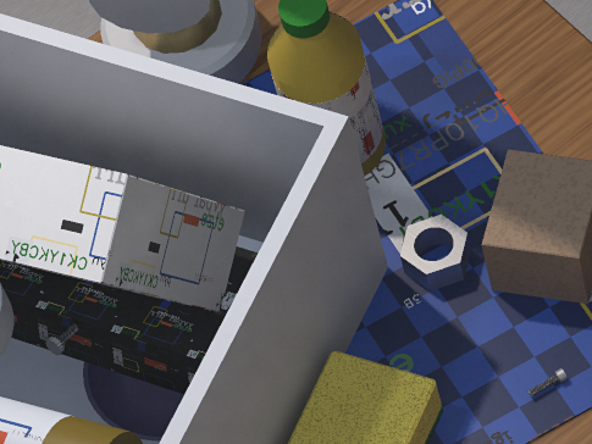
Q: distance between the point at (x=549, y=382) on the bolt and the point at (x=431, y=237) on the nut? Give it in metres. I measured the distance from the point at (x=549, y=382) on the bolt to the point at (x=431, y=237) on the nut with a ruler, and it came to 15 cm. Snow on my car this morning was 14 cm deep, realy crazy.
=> 0.15
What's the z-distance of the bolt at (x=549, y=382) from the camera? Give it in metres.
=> 3.03
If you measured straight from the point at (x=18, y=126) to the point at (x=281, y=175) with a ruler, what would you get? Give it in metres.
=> 0.23
